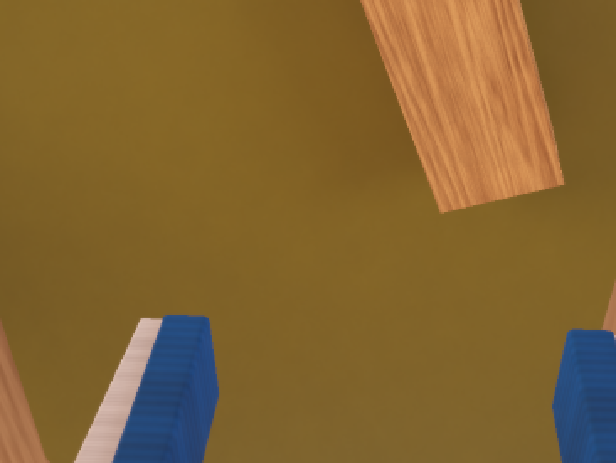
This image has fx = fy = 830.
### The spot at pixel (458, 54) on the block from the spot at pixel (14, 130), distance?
approximately 0.169 meters

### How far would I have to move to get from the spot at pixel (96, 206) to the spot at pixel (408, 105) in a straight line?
approximately 0.141 meters

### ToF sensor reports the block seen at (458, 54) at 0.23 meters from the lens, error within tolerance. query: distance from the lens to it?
0.23 meters

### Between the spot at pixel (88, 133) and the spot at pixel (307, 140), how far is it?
approximately 0.078 meters

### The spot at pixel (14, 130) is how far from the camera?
approximately 0.306 meters

